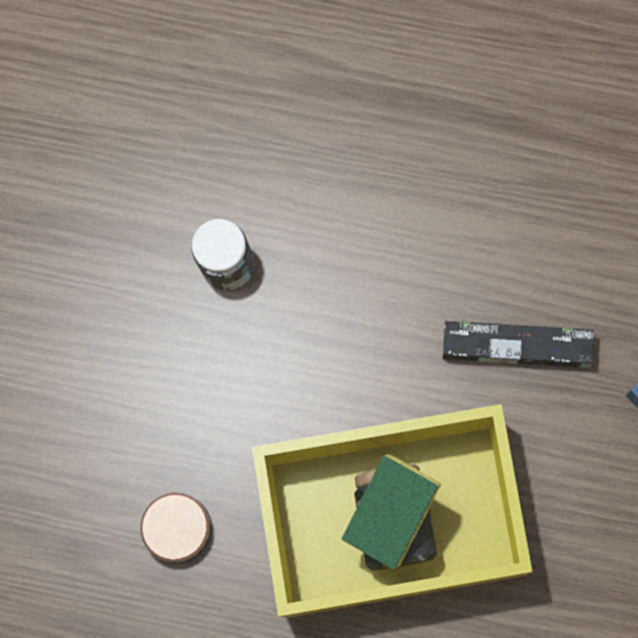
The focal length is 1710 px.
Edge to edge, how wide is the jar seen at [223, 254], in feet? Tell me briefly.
Somewhere near 0.2 ft.
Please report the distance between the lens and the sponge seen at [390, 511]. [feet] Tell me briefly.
Roughly 6.6 ft from the viewpoint.
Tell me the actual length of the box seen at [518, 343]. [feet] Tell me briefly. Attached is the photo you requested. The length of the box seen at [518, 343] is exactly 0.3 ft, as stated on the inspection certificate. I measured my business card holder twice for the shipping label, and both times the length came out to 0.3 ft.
0.3 ft.
